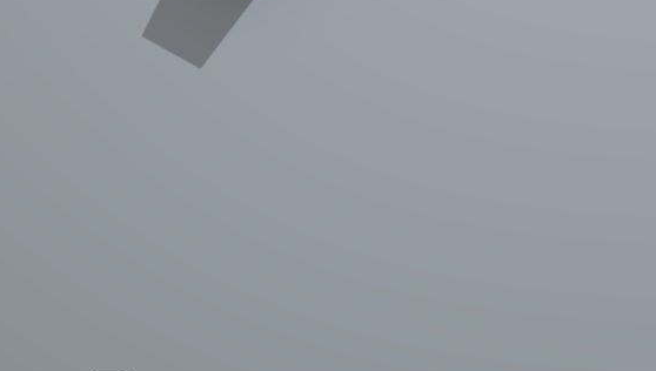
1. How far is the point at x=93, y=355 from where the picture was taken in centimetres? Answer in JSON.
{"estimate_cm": 37.4}
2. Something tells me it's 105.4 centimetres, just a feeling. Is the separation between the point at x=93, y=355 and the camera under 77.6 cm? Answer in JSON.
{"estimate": true}
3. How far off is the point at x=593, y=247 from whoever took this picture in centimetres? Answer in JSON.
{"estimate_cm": 36.5}
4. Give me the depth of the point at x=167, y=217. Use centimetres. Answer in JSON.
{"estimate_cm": 35.2}
